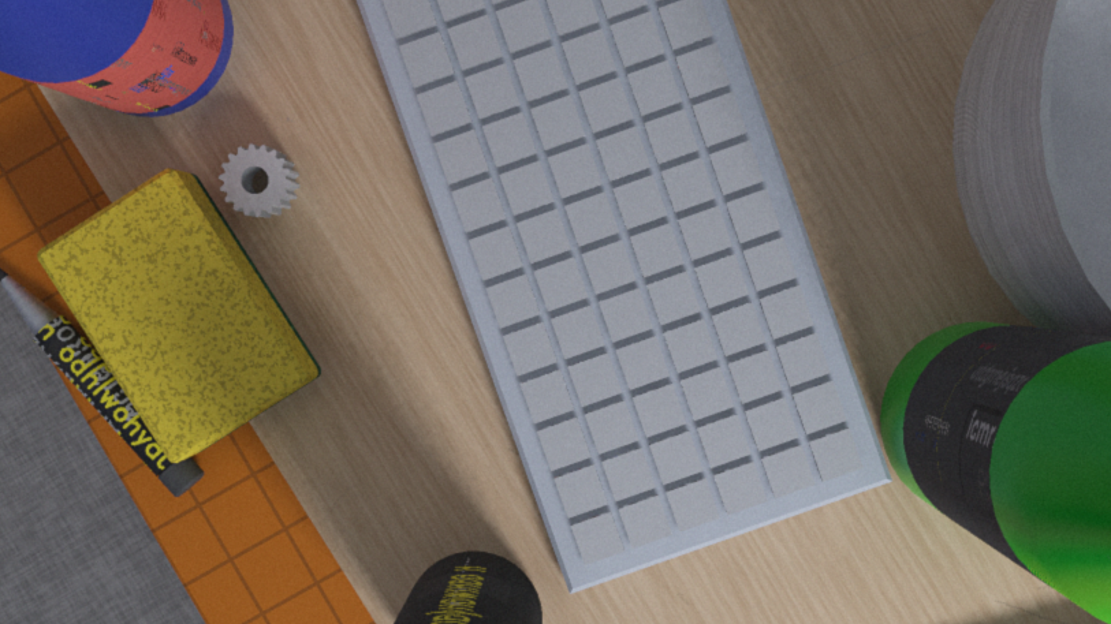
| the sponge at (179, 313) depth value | 521 mm |
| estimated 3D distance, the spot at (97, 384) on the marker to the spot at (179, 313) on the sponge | 51 mm |
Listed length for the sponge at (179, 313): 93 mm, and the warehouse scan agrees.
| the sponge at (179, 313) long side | 93 mm |
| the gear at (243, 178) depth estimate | 540 mm |
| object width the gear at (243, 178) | 26 mm |
